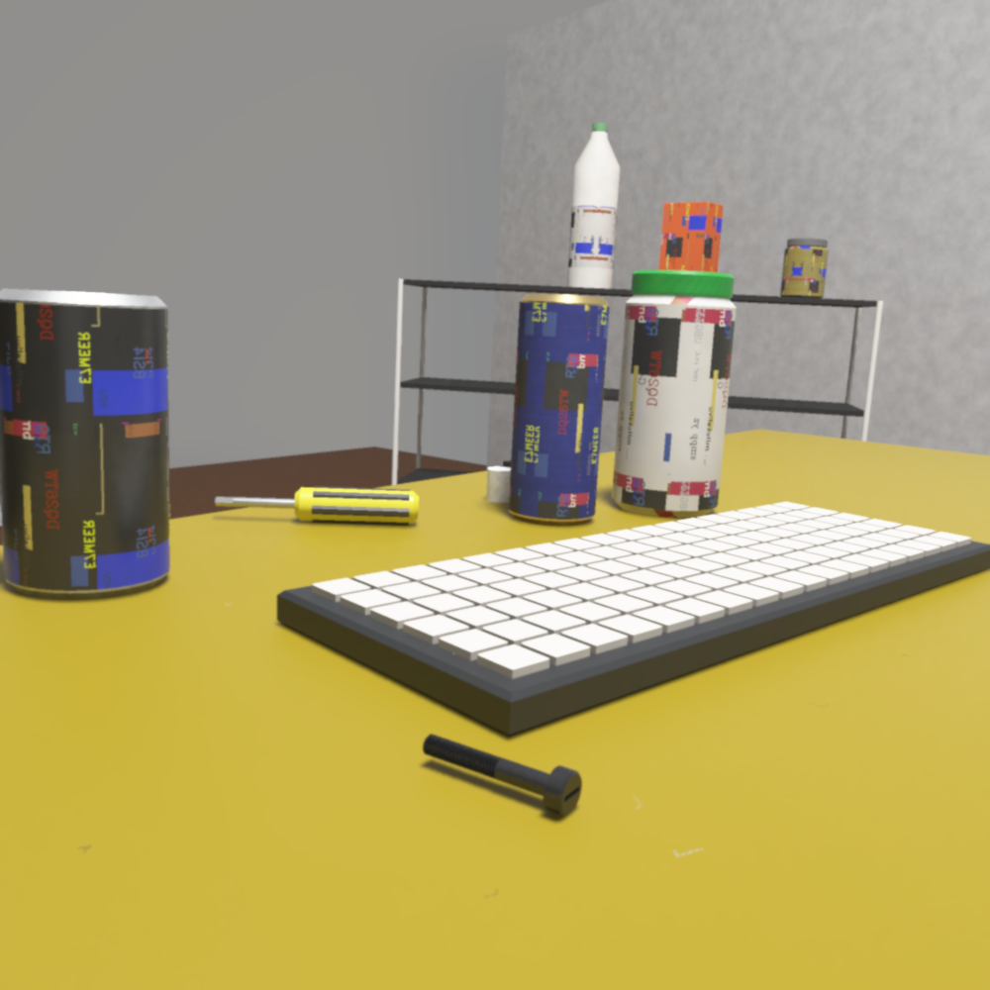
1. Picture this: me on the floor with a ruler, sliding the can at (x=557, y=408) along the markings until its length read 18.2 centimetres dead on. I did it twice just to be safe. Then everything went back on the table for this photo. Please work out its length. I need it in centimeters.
18.2
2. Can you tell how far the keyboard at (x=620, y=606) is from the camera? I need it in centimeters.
50.8
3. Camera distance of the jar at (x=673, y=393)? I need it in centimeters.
83.6
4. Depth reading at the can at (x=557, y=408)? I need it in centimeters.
78.2
